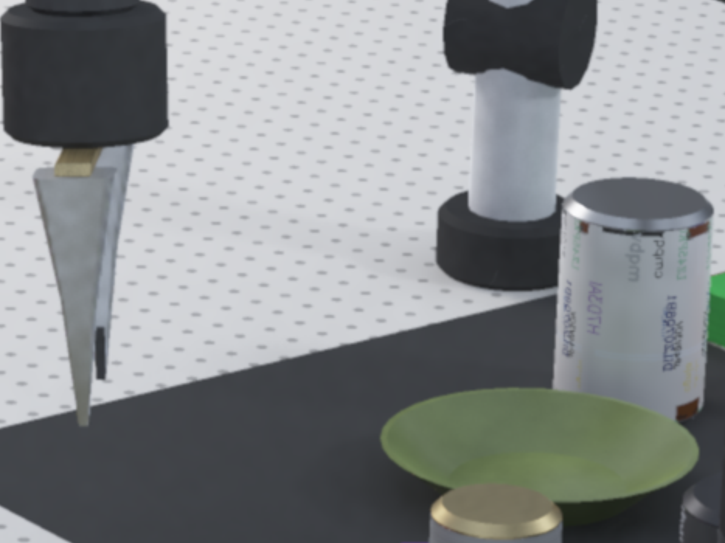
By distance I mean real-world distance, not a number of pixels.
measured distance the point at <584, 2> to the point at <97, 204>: 59 cm
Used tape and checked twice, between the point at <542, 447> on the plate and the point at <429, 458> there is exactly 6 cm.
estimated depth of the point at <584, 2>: 266 cm
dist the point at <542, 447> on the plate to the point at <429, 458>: 6 cm
